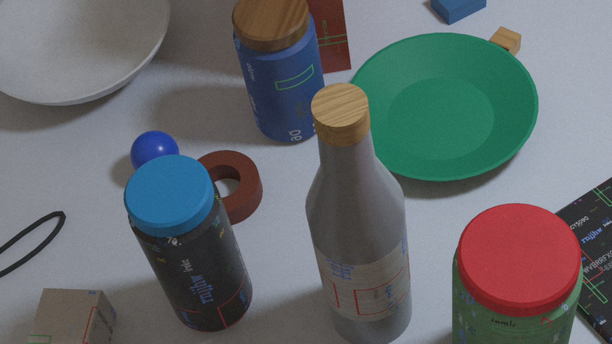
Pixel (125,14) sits 0.874 metres from the camera.
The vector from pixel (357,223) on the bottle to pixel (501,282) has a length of 0.087 metres.
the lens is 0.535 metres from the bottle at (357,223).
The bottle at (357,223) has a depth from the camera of 0.535 metres.
